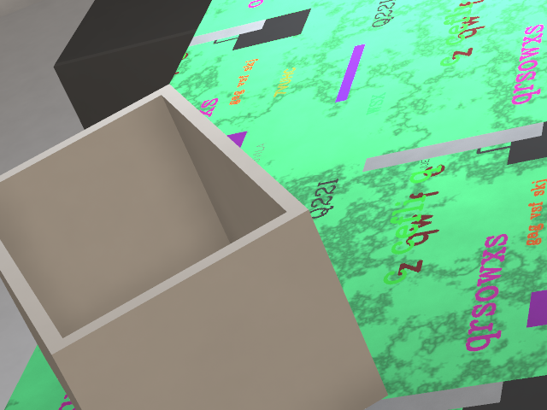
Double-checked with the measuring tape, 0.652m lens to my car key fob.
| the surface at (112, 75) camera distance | 3.082m. |
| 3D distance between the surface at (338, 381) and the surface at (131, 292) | 0.299m. |
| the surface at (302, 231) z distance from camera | 1.159m. |
